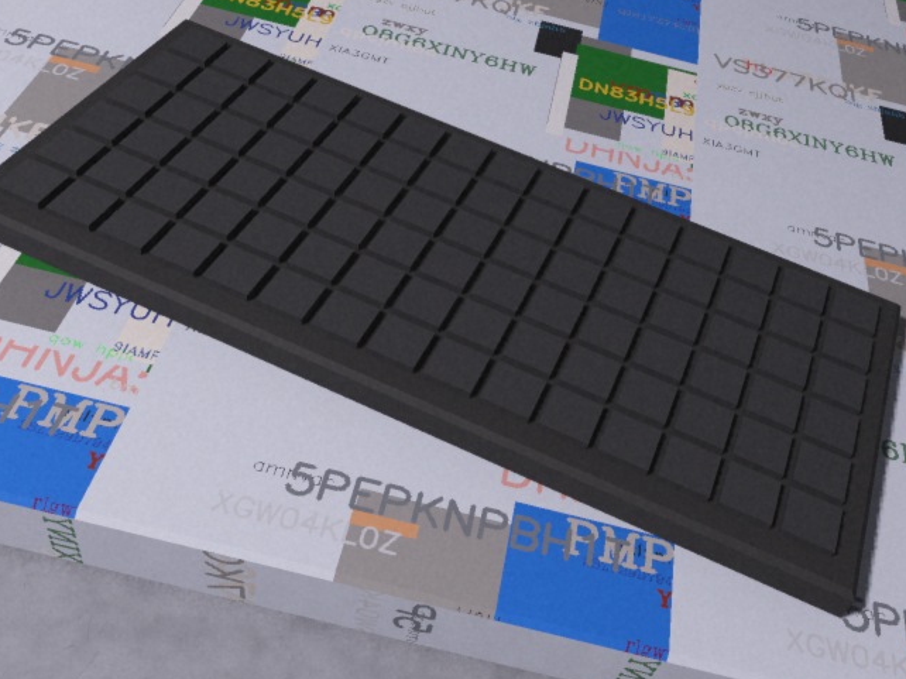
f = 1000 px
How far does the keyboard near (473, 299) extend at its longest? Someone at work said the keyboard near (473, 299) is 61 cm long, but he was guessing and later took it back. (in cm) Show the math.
Distance ≈ 33.4 cm
Edges: (74, 106), (876, 464)
Span in pixels = sqrt((876 - 74)^2 + (464 - 106)^2) = 878 px
Real span = distance * span in pixels / focal length = 33.4 * 878 / 1000 = 29.3 cm
